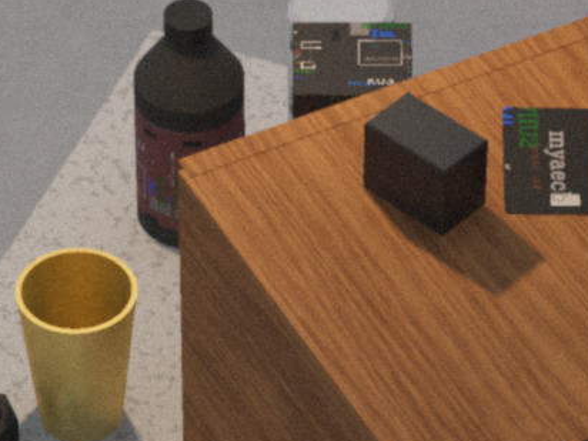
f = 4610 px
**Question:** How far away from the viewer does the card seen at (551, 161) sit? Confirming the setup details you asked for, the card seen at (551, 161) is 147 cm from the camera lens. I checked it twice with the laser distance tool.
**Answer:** The answer is 147 cm.

